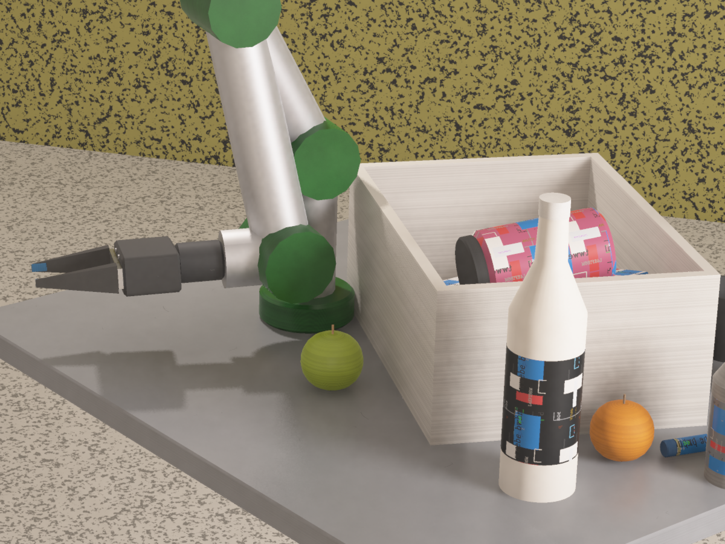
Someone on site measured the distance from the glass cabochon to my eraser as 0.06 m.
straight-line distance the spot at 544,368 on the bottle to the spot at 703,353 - 0.27 m
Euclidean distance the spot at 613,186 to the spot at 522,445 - 0.5 m
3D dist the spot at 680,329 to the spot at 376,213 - 0.38 m
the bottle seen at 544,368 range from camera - 2.19 m
